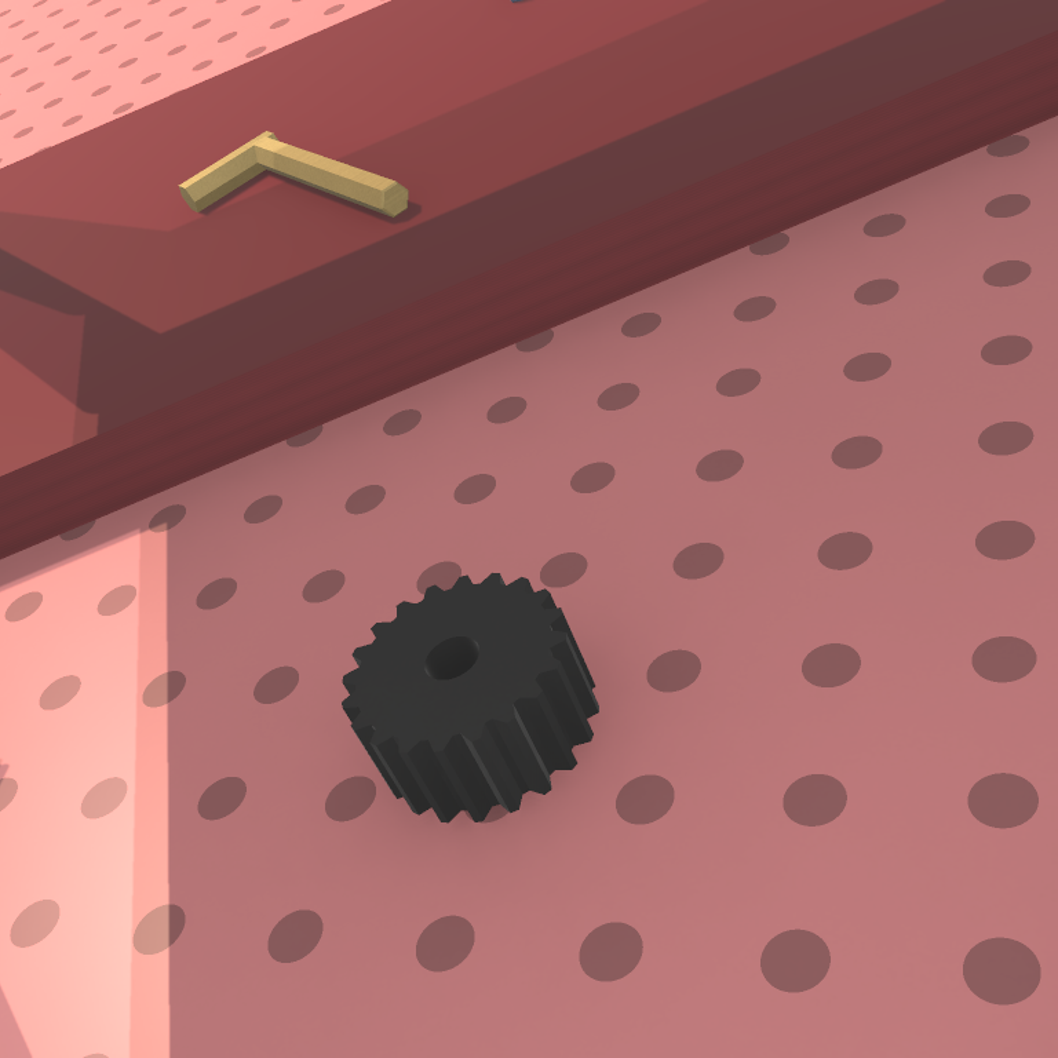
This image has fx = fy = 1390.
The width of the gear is 3 centimetres.
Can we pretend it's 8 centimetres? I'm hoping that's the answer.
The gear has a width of 3 centimetres.
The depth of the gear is 18 centimetres.
